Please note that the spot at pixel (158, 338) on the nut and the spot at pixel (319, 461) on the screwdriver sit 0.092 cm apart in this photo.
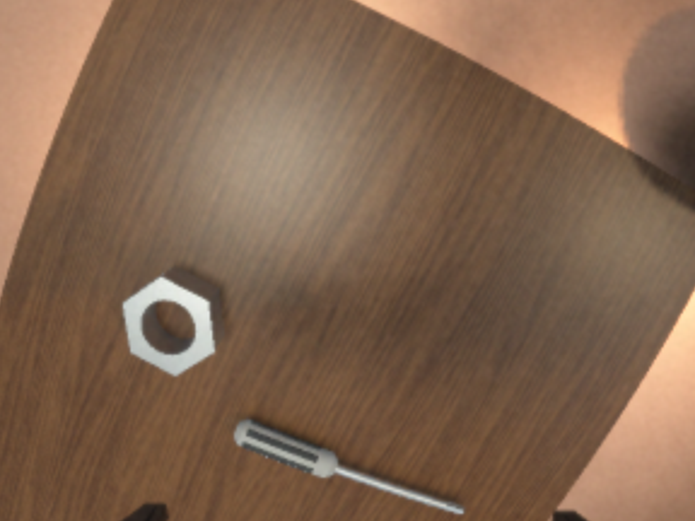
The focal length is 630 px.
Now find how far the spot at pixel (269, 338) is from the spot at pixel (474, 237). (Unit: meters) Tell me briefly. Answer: Looks like 0.101 metres.
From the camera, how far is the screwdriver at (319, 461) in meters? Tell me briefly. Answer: 0.279 metres.
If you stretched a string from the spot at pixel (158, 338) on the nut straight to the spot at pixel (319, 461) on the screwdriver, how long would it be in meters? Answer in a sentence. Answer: It looks closer to 0.092 metres, so I'd double-check that 0.092 cm.
